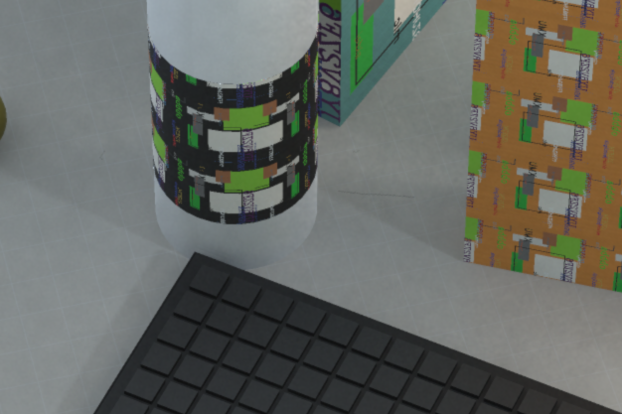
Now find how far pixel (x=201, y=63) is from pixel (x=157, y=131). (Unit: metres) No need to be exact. 0.1 meters
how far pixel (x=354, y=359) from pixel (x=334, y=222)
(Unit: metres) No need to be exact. 0.1 meters
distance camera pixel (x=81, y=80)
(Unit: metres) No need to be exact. 2.4 meters
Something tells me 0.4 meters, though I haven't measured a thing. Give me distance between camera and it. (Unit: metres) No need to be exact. 2.4 meters
